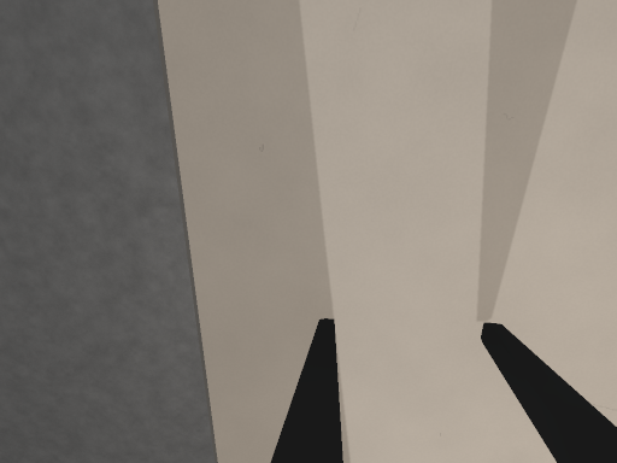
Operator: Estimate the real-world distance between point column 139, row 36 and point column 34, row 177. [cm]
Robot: I get 48.6 centimeters.
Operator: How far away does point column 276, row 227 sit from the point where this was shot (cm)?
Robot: Close to 12.1 centimeters.
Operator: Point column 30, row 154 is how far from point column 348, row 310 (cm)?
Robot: About 117.6 centimeters apart.
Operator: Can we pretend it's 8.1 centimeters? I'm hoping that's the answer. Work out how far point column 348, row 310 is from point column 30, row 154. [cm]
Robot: Roughly 117.6 centimeters in a straight line.
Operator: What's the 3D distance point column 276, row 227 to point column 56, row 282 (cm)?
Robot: Just about 127.8 centimeters.
